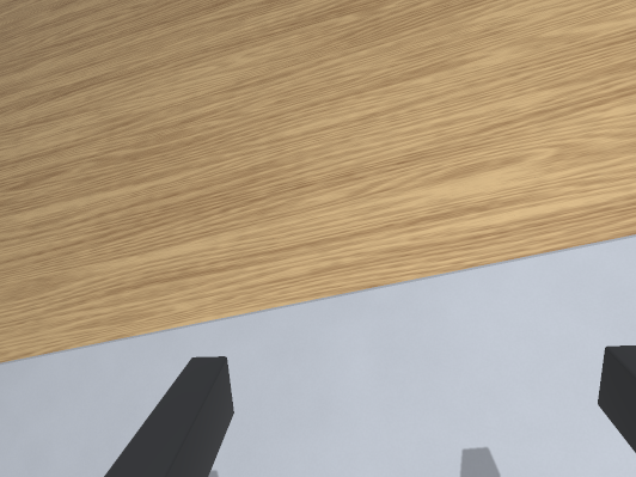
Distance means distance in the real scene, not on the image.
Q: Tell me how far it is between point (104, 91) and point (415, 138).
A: 120.5 centimetres.
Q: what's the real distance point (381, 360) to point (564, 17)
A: 141.8 centimetres.
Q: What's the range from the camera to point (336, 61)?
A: 148.1 centimetres.
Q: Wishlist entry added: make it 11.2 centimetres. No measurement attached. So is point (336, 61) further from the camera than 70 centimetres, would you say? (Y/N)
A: Y.
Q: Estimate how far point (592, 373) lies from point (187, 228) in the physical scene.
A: 127.5 centimetres.
